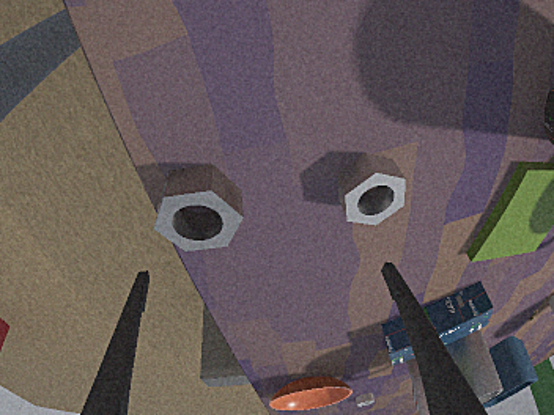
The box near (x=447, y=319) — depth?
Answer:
28.7 cm.
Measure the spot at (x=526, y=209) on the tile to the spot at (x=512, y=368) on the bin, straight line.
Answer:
37.2 cm.
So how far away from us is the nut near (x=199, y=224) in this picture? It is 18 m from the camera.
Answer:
I think there's been a mix-up: it looks like 18.2 cm, not 18 m.
